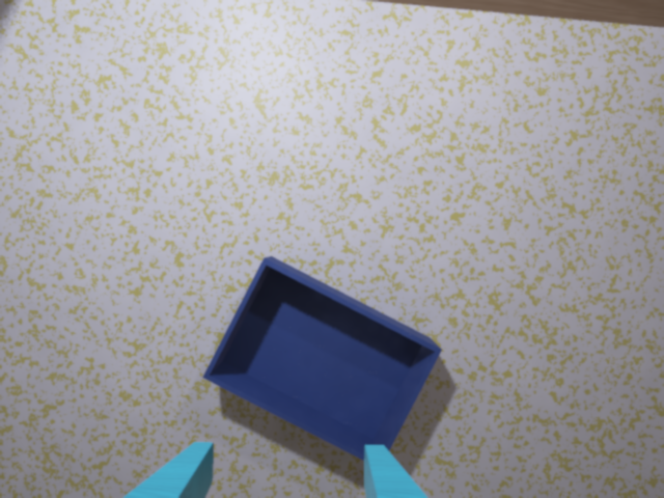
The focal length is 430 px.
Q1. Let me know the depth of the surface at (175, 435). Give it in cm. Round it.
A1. 47

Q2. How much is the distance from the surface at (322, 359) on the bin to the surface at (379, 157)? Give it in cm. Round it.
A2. 22

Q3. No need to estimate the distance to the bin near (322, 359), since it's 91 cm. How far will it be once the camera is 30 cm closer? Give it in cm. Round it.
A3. 61

